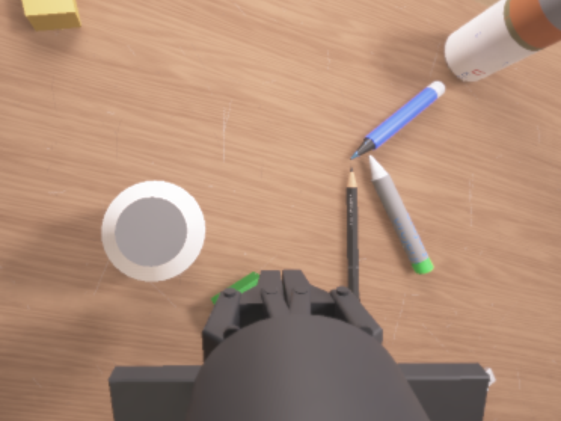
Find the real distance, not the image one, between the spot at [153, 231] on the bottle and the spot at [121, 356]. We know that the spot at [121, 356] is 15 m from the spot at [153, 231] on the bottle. It looks closer to 14.6 cm, so I'd double-check that 15 m.
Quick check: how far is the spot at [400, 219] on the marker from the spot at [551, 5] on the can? The distance is about 18.5 cm.
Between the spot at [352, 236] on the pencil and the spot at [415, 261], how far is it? ~6.3 cm
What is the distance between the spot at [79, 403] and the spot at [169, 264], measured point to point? 14.8 cm or so.
